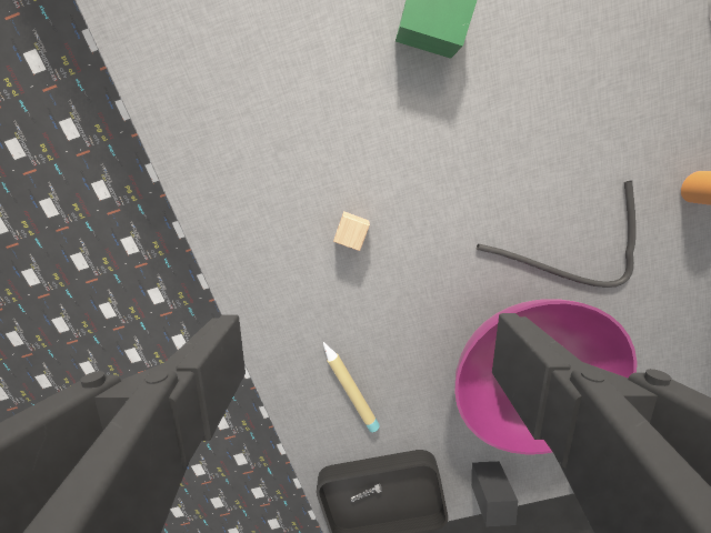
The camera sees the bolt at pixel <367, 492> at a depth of 453 millimeters.
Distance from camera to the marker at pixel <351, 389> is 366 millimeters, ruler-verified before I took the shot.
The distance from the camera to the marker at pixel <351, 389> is 366 millimeters.
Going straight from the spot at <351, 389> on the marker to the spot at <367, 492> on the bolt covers 151 millimeters.
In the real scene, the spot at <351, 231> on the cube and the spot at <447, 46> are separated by 161 millimeters, point to point.
